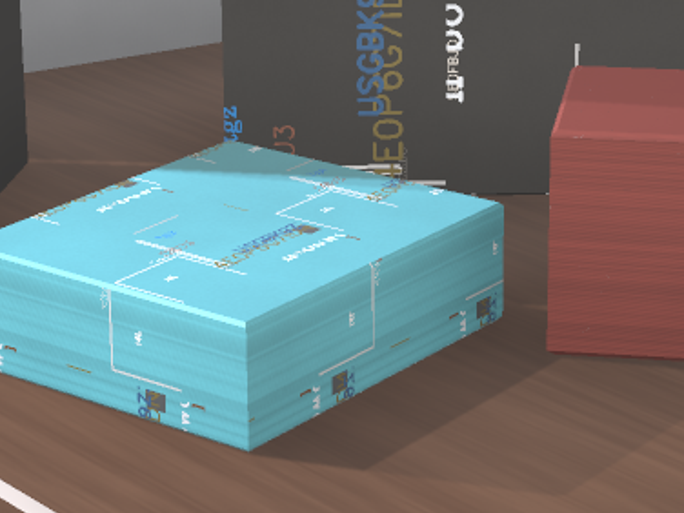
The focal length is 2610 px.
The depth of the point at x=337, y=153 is 63.2 cm.
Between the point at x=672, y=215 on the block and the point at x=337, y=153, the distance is 12.7 cm.
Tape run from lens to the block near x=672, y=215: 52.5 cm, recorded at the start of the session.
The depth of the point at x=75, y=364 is 51.9 cm.
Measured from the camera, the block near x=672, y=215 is 52.5 cm away.
